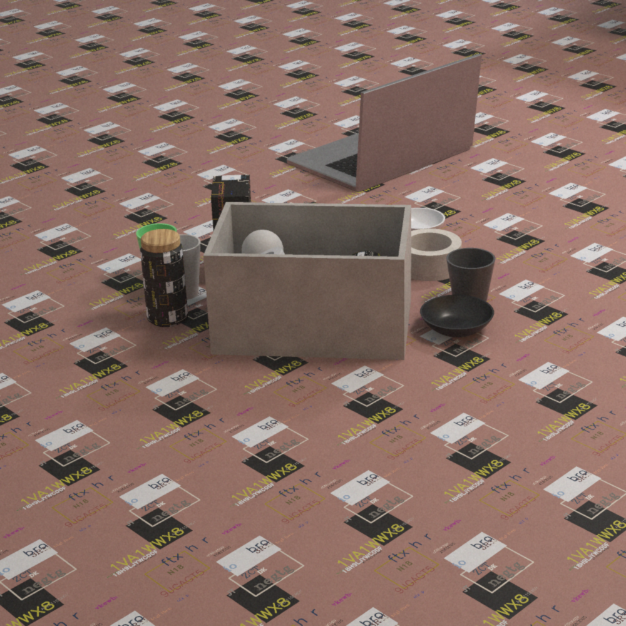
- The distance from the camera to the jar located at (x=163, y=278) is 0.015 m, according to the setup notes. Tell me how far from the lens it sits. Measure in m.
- That 0.015 m doesn't fit this picture. I'd estimate 2.15 m.
